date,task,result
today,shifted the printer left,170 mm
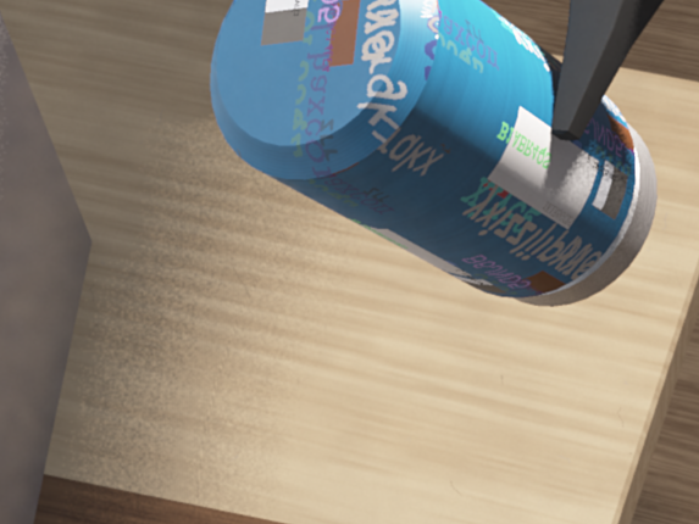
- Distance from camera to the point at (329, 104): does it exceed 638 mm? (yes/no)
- no
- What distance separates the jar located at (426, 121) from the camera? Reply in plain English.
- Looks like 513 mm.
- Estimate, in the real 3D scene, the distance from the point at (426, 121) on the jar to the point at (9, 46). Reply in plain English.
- It's about 431 mm.
